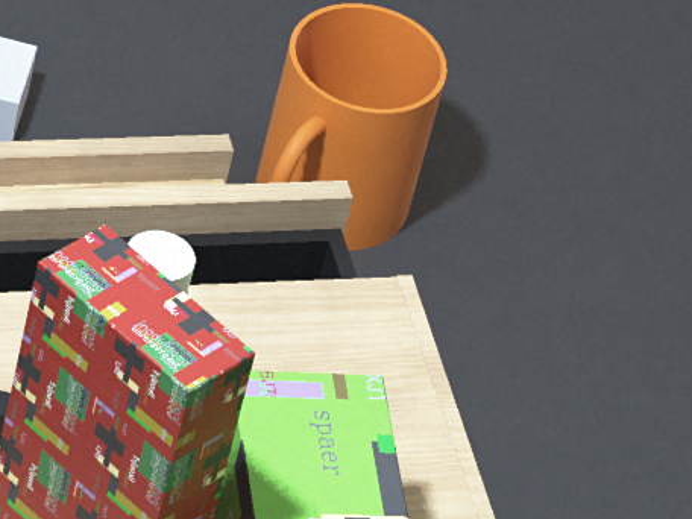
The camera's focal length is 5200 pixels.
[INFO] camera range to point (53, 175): 2.66 meters
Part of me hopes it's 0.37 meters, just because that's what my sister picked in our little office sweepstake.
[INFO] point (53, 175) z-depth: 2.66 meters
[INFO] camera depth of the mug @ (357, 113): 2.75 meters
